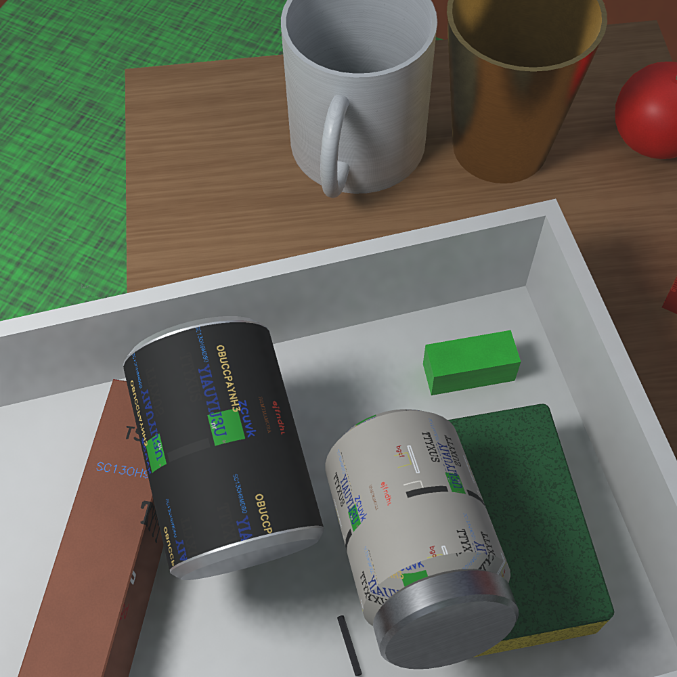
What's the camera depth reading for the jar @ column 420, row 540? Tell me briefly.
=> 40.5 cm or so.
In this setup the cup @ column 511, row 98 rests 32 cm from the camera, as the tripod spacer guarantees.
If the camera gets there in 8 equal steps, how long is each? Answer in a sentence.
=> That would be 4 cm.
